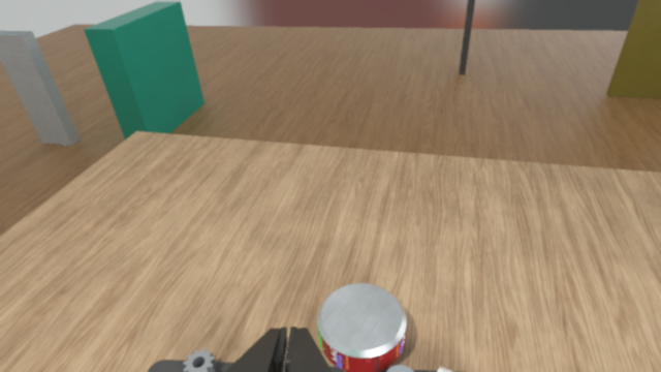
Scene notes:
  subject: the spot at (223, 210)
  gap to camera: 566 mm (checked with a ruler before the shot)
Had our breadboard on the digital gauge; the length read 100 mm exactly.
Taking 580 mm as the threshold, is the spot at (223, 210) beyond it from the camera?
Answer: No
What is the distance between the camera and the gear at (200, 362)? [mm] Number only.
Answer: 370
